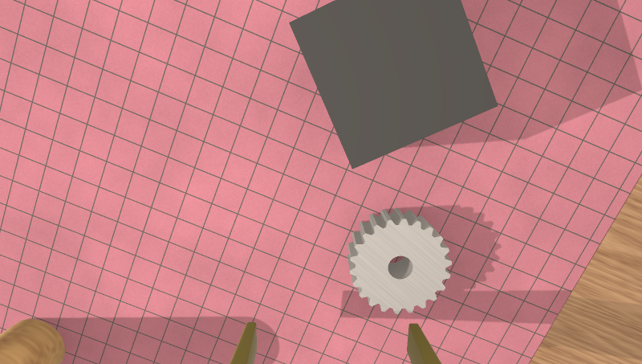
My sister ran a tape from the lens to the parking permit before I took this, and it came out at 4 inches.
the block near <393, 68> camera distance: 4.6 inches
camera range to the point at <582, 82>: 6.4 inches
